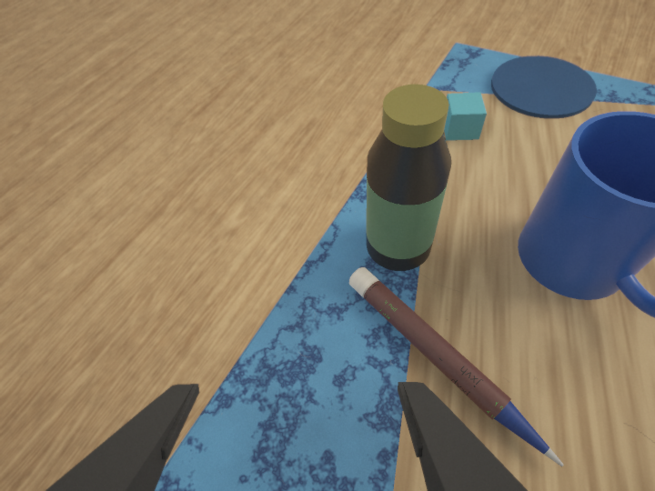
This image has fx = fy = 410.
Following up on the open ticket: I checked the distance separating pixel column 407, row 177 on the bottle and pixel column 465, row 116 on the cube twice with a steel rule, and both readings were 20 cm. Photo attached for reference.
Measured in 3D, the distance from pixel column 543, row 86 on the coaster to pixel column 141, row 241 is 192.5 cm.
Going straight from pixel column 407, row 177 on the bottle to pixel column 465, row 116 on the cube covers 20 cm.
